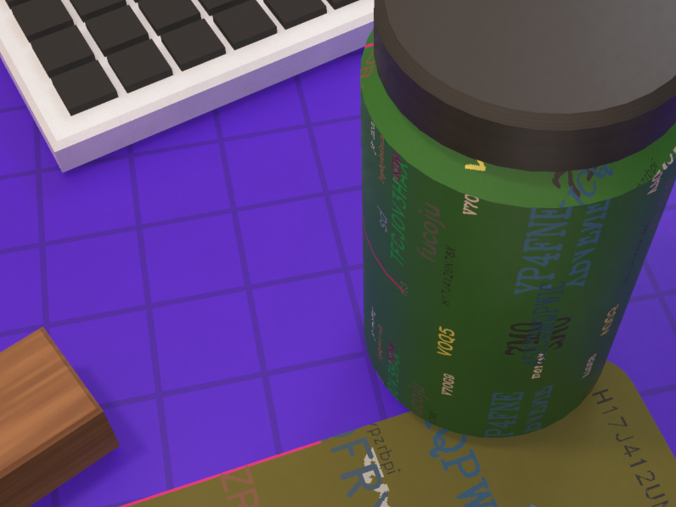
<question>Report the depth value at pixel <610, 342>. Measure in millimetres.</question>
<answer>251</answer>
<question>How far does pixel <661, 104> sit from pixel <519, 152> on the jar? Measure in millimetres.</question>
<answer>26</answer>
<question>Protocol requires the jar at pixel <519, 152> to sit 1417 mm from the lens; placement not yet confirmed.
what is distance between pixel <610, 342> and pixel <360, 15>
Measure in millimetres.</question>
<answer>153</answer>
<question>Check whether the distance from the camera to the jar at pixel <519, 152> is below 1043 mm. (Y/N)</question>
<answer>Y</answer>
